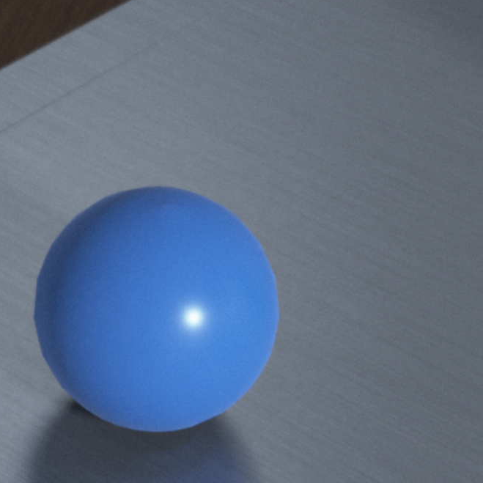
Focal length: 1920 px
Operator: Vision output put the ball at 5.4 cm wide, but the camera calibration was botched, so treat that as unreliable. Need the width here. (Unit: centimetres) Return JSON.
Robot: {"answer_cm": 4.2}
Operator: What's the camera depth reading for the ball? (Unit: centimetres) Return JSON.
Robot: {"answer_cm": 31.5}
